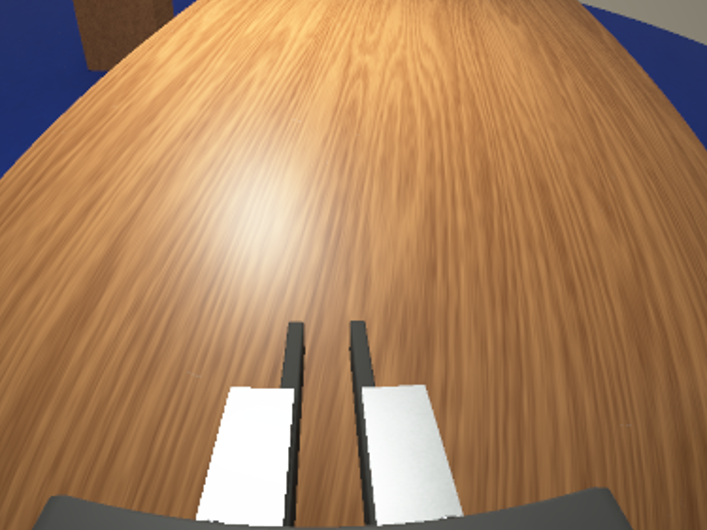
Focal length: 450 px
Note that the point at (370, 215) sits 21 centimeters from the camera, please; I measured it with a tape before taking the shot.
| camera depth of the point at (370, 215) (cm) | 21 |
